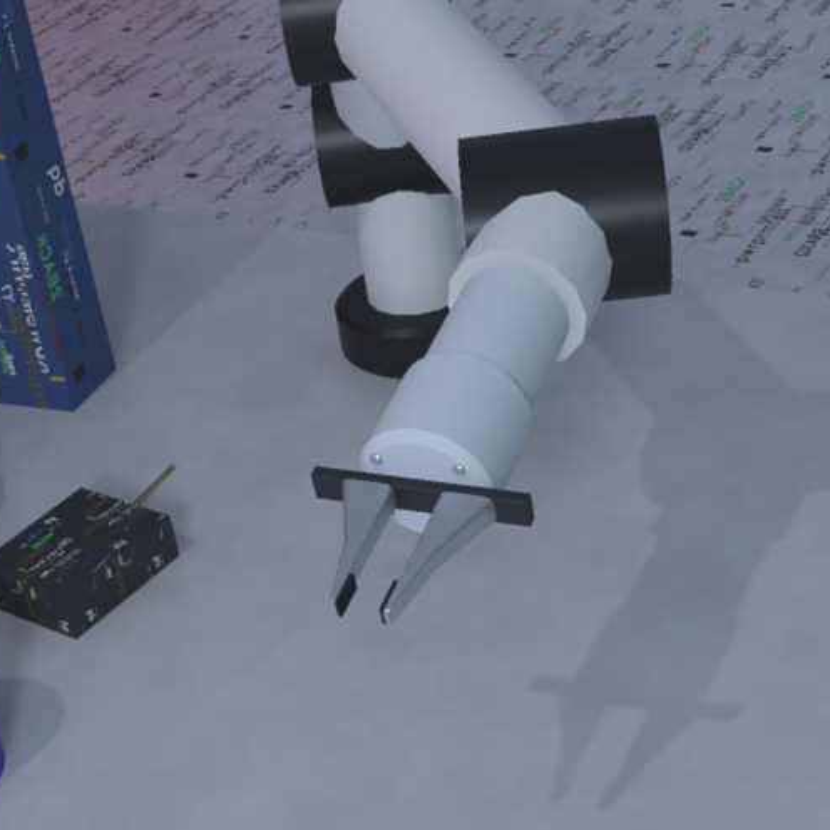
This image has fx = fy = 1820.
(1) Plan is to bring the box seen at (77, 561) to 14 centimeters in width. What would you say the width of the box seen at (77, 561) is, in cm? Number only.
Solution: 9
